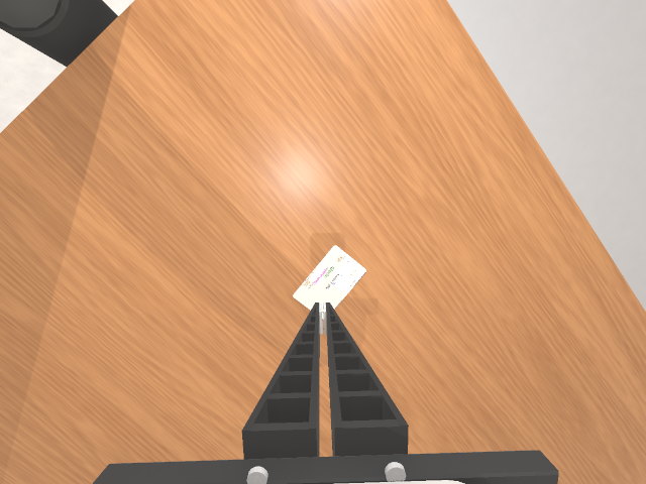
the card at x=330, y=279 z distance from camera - 290 mm
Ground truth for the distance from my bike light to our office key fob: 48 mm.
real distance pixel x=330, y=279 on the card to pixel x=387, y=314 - 89 mm
